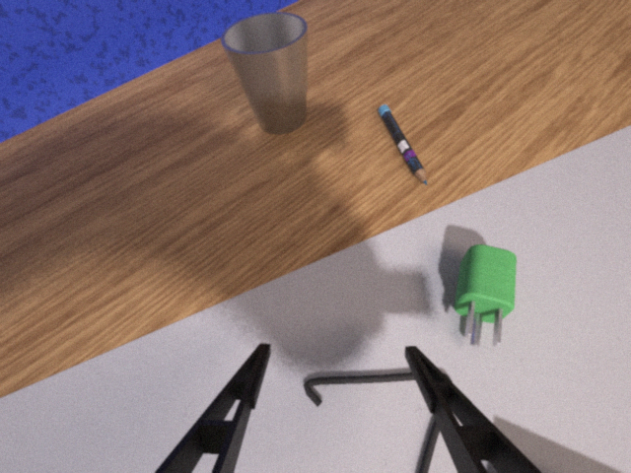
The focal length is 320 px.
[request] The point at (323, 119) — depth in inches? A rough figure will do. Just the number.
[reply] 12
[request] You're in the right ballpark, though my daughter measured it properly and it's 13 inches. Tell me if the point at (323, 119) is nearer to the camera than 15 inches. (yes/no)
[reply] Yes.
